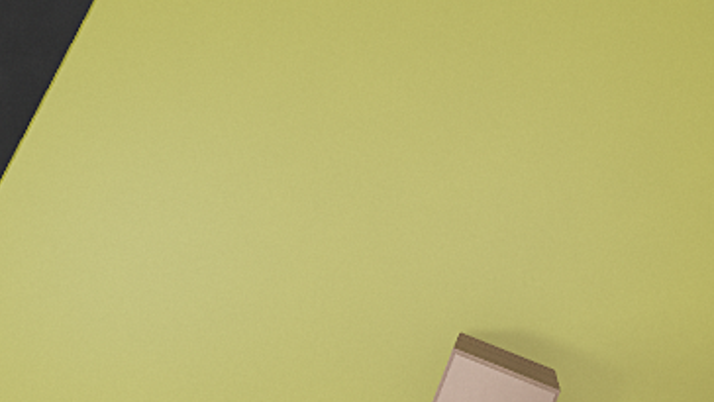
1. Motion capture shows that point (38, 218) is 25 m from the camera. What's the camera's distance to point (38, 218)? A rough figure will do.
It looks closer to 25 centimeters, so I'd double-check that 25 m.
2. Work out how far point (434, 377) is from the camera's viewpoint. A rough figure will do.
About 23 centimeters from the camera.
